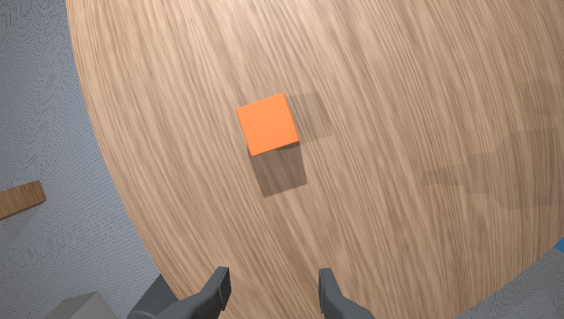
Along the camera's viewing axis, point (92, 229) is 131 cm out.
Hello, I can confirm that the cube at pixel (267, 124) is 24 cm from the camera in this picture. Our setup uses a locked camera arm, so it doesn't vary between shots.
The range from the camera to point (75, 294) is 136 cm.
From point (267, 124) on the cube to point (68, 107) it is 155 cm.
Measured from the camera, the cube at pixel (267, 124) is 24 cm away.
